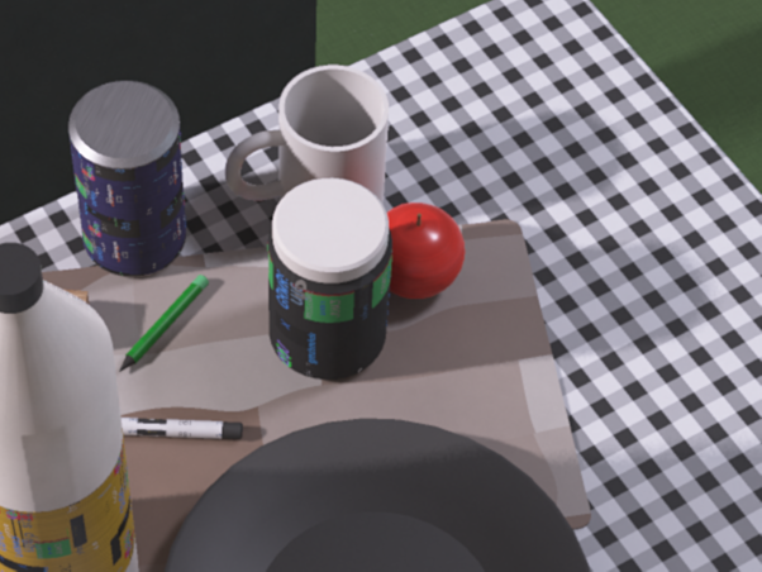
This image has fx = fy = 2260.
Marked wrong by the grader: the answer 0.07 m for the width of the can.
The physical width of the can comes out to 0.06 m.
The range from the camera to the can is 1.33 m.
